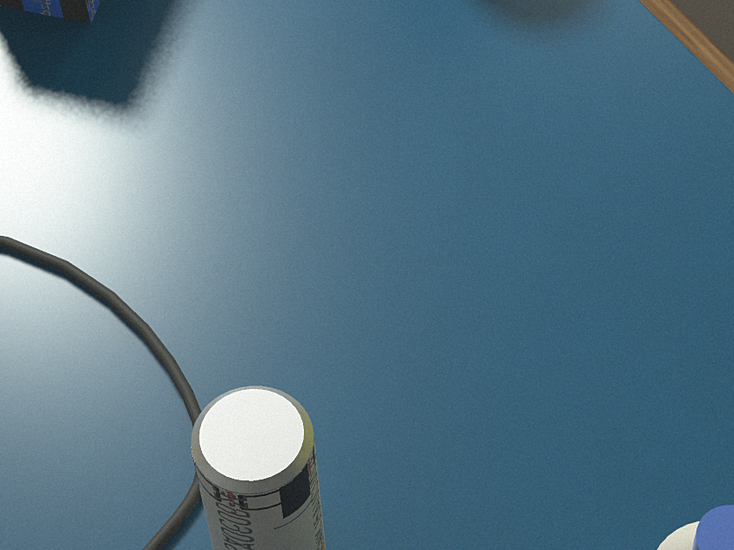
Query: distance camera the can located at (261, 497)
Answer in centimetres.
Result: 79.9
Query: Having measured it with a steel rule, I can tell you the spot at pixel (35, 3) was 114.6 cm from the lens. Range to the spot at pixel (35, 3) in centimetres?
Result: 114.6
